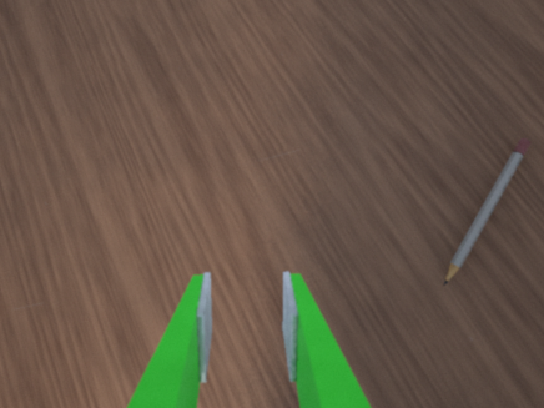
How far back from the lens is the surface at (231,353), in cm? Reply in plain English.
Measured from the camera, the surface at (231,353) is 38.9cm away.

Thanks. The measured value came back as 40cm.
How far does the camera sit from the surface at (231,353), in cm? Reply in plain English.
Measured from the camera, the surface at (231,353) is 40cm away.

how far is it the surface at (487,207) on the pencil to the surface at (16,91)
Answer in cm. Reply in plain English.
The straight-line distance between the surface at (487,207) on the pencil and the surface at (16,91) is 53.3cm.

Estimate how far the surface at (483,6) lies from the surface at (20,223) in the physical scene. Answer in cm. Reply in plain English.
Straight-line distance, the surface at (20,223) to the surface at (483,6): 53cm.

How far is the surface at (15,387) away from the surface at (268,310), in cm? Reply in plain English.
The vector from the surface at (15,387) to the surface at (268,310) has a length of 27.4cm.

